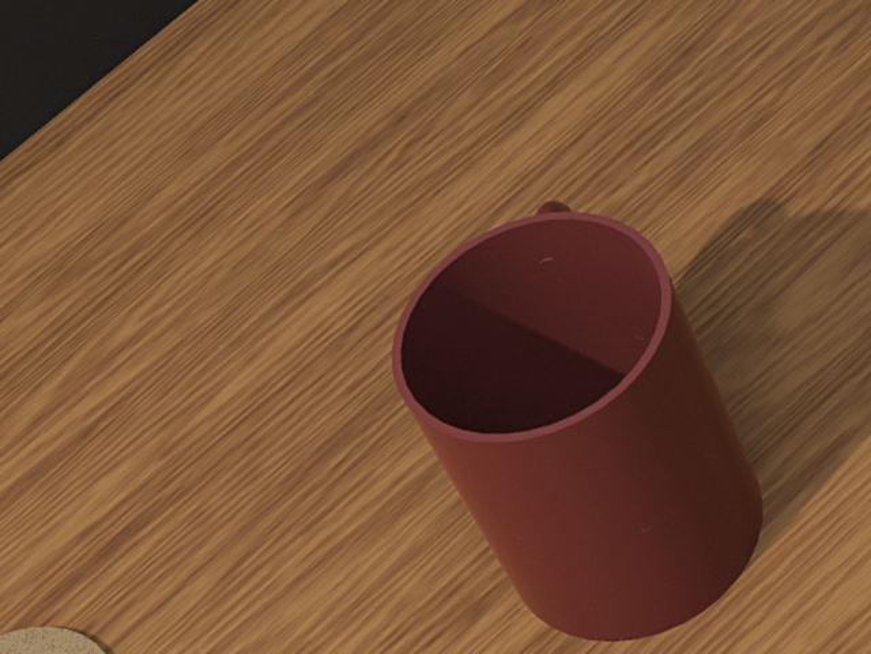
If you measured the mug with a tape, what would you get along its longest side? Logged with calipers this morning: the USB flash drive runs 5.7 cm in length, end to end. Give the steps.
Distance from the camera ≈ 74.9 cm
Endpoints: (478, 236), (698, 613)
Apparent span = √((698 − 478)² + (613 − 236)²) = 436 px
Focal length ≈ 2320 px
Real span = distance from the camera × apparent span ÷ focal length = 74.9 × 436 ÷ 2320 = 14.1 cm
